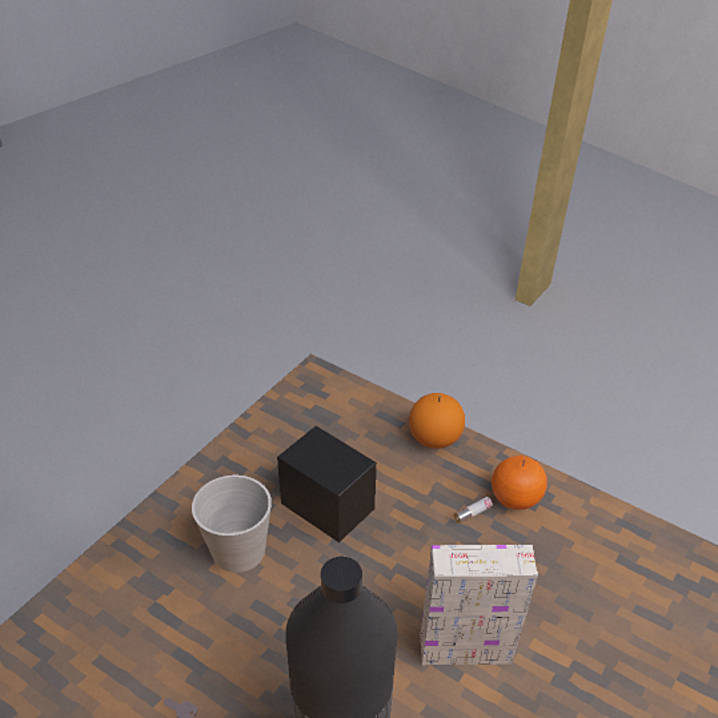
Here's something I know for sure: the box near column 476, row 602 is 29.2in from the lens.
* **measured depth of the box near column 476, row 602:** 29.2in
